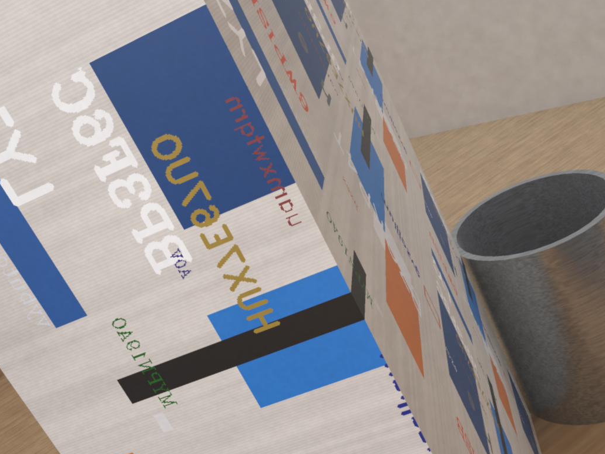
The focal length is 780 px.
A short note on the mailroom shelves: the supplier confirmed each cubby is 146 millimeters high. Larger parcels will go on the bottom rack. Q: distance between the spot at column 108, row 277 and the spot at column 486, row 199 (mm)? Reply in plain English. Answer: The Euclidean distance from the spot at column 108, row 277 to the spot at column 486, row 199 measures 263 millimeters.
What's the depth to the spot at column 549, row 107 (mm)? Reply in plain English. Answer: The camera sees the spot at column 549, row 107 at a depth of 3165 millimeters.
